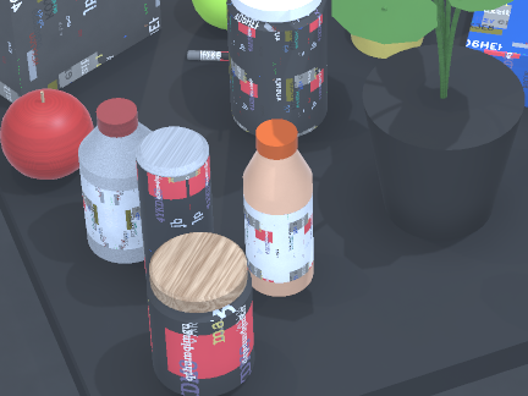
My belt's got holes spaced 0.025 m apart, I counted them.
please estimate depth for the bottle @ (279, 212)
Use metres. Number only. 1.5
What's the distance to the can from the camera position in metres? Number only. 1.4
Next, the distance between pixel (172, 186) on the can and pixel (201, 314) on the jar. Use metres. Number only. 0.1
